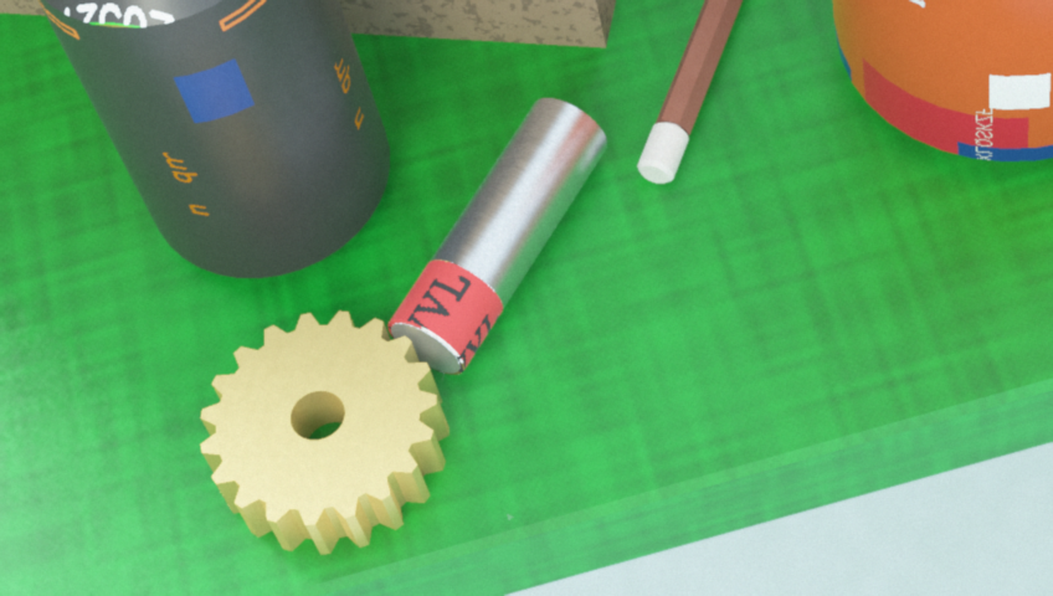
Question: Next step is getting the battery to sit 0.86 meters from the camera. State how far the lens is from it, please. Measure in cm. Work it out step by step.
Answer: Real size ≈ 2.0 cm
Opposite edges: (464, 212), (534, 258)
Size in the image = √((534 - 464)² + (258 - 212)²) = 84 px
Focal length ≈ 2470 px
Distance = focal length × real size / size in the image = 2470 × 2.0 / 84 = 58.8 cm
